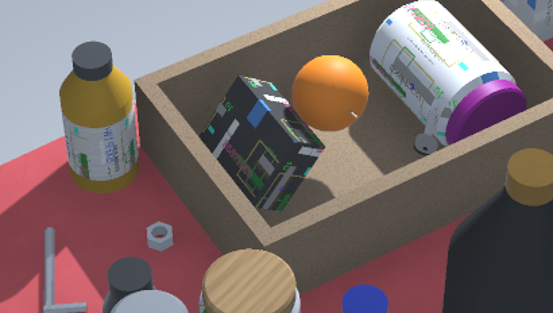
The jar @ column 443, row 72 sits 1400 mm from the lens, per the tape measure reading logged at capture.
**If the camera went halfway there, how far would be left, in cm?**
70 centimetres

